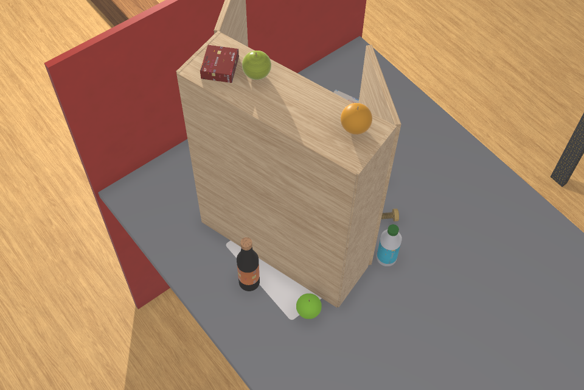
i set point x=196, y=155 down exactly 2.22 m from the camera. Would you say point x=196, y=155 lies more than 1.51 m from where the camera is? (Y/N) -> Y
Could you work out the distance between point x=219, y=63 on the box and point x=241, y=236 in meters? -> 0.7 m
